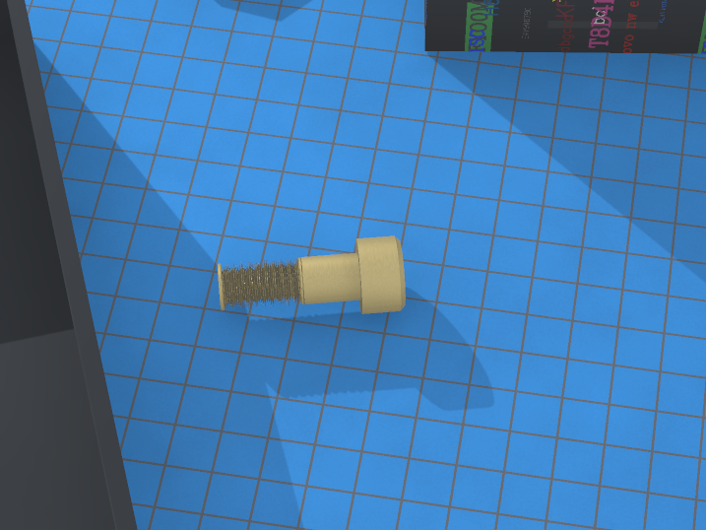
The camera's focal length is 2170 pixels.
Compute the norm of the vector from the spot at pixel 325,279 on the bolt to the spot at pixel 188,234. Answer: Around 2.3in.
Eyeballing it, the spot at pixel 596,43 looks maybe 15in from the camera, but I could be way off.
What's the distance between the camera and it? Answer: Its depth is about 30.5in.
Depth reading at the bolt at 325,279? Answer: I'd estimate 27.6in.
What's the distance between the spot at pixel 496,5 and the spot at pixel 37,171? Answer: 6.7in or so.
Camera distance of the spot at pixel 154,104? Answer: 30.2in or so.
